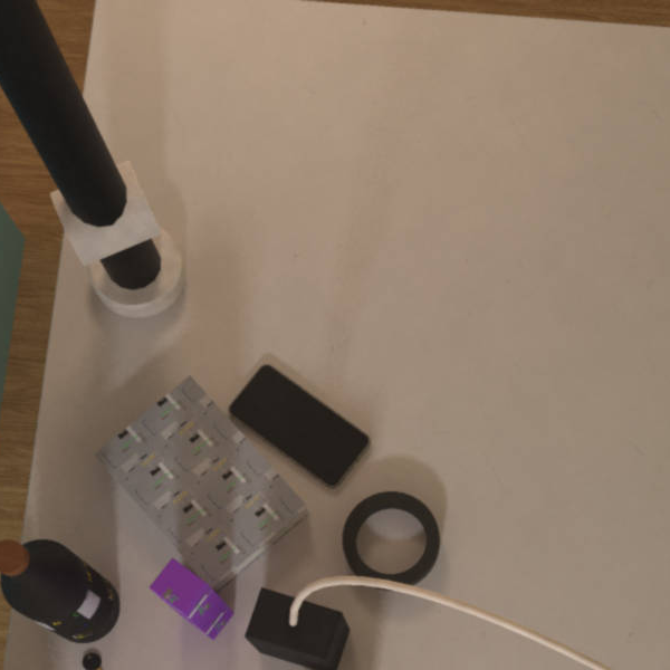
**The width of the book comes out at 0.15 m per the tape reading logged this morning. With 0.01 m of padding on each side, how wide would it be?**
0.17 m

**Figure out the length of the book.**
0.23 m

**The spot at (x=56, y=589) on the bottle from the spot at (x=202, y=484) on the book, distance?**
0.28 m

